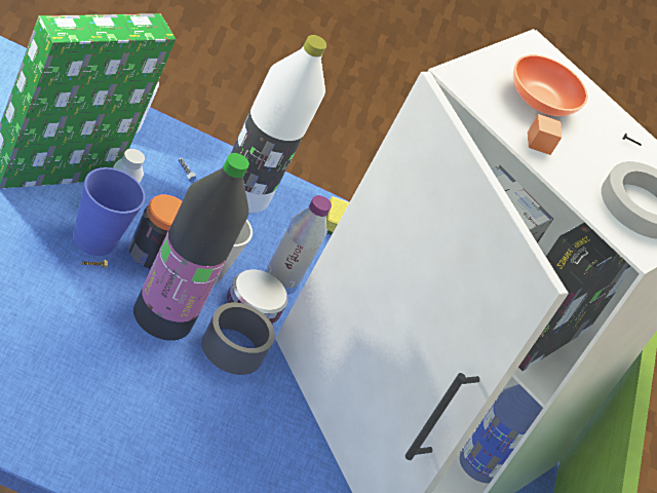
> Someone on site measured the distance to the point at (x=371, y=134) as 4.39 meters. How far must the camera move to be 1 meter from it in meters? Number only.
3.39
